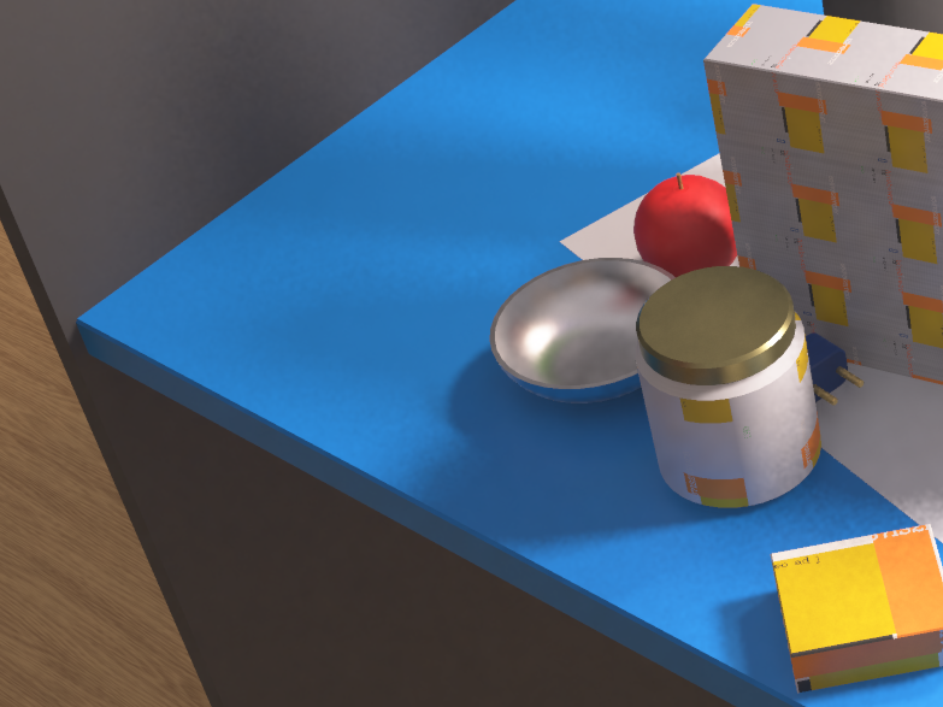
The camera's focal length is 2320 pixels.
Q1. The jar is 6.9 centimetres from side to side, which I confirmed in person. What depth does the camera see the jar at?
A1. approx. 93.7 centimetres

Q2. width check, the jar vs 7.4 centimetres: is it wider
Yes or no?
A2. no

